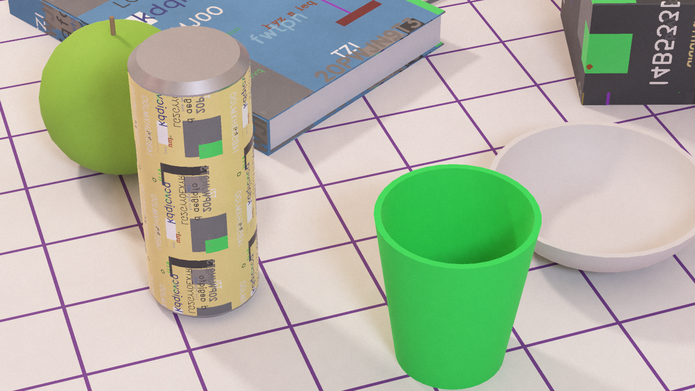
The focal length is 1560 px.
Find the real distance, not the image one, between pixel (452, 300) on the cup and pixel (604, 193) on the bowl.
0.181 metres.
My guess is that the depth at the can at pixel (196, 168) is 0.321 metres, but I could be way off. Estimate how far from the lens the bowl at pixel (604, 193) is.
0.809 metres.
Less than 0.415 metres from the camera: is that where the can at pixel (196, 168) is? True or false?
False.
